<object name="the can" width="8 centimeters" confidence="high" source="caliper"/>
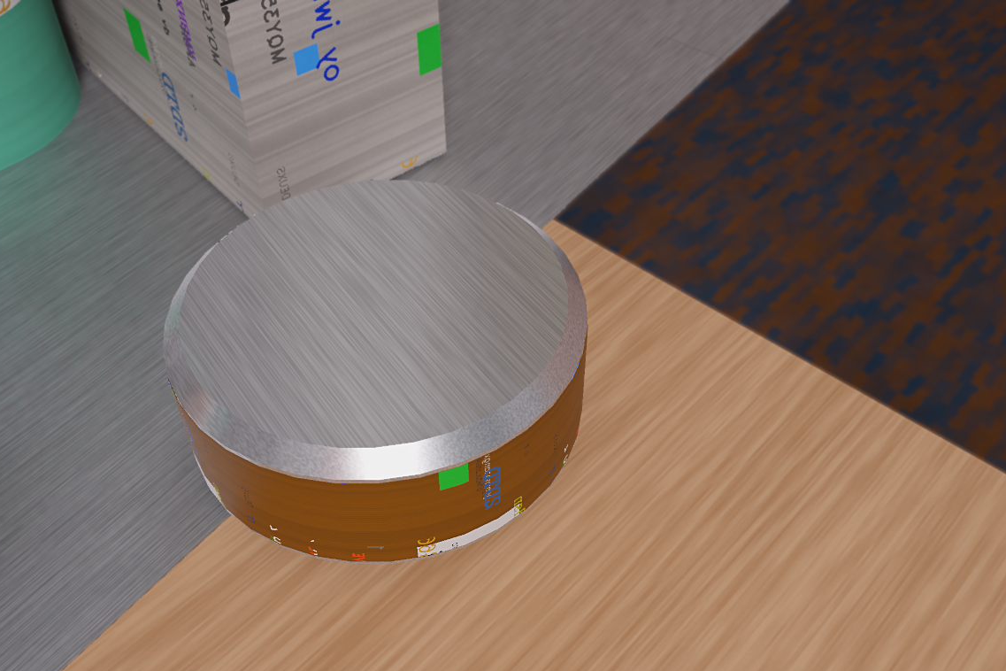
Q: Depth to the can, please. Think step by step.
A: Actual size = 8.0 cm (from the question)
Edges: (166, 371), (584, 371)
Apparent size = 584 - 166 = 418 px
Focal length: about 1060 px
Distance = focal length * actual size / apparent size = 1060 * 8.0 / 418 = 20.3 cm
